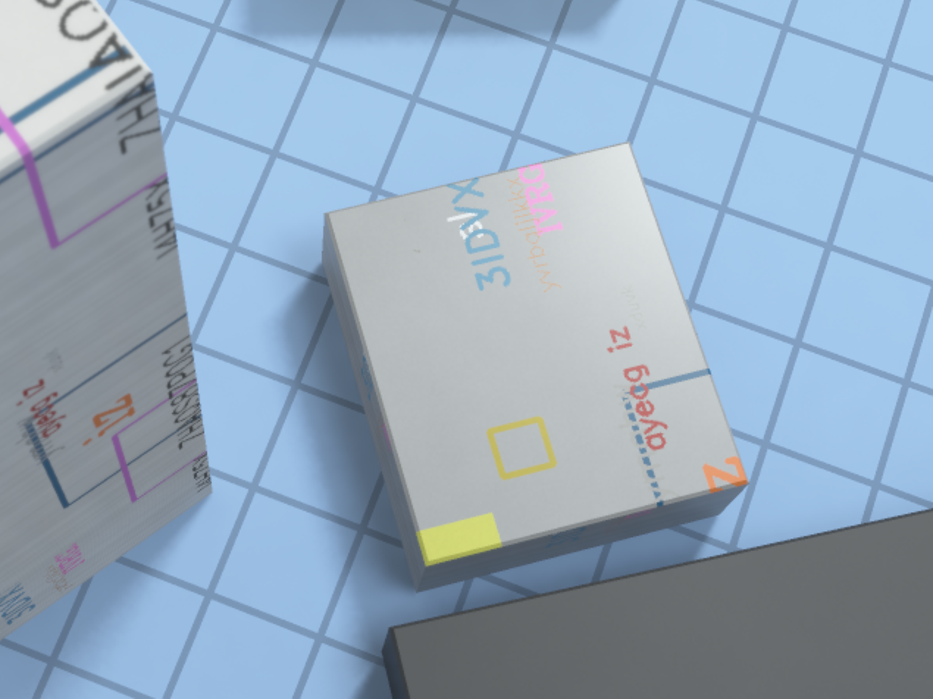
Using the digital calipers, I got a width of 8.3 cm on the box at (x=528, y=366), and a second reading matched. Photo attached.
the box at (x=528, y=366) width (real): 8.3 cm
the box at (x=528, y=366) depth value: 44 cm
